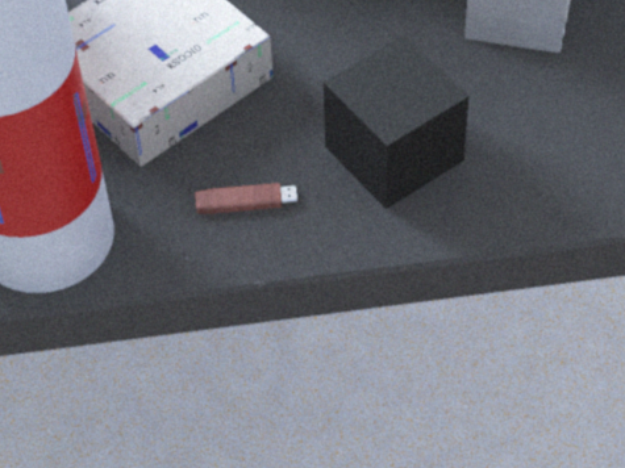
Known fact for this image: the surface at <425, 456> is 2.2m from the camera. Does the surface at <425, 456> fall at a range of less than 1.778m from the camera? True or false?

False

